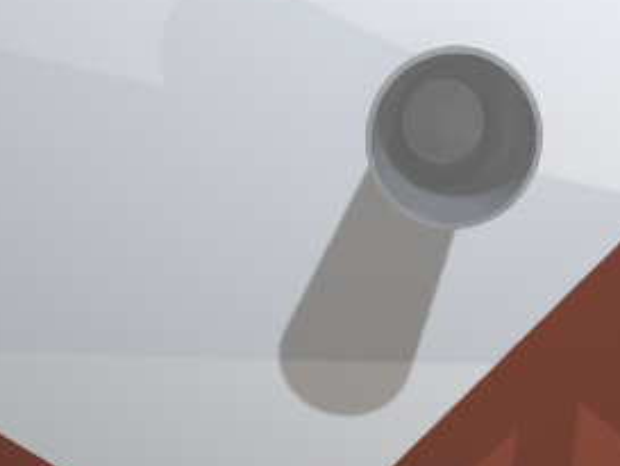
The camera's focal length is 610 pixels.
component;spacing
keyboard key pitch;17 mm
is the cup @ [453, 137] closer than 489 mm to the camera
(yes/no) yes
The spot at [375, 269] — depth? I'd estimate 432 mm.
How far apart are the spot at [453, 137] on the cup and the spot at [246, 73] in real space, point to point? I'd say 137 mm.
